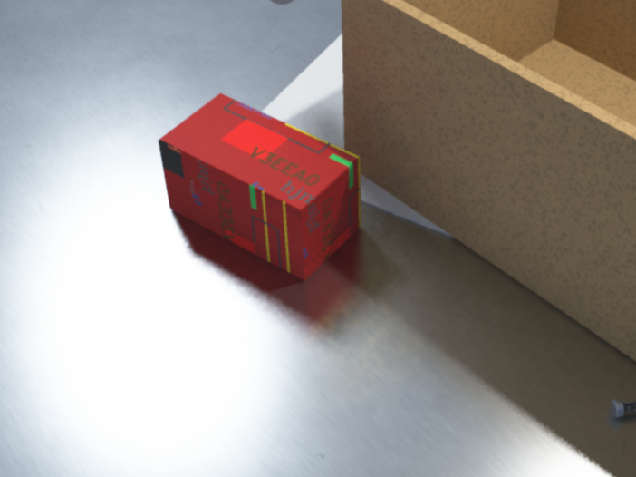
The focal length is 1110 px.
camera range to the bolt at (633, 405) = 70.3 centimetres
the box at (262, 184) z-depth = 77.1 centimetres
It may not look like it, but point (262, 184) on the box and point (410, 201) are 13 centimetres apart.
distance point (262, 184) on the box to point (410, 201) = 13 centimetres
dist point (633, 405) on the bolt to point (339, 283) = 21.7 centimetres
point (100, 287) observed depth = 79.4 centimetres
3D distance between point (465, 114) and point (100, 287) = 28.3 centimetres
